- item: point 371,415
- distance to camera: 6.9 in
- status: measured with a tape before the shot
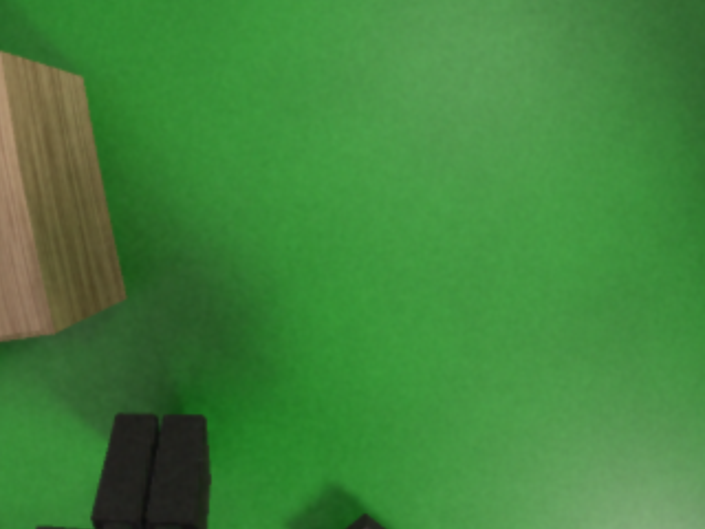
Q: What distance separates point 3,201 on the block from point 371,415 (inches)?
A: Straight line: 4.5 in.
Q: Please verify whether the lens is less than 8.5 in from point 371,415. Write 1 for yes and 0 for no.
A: 1
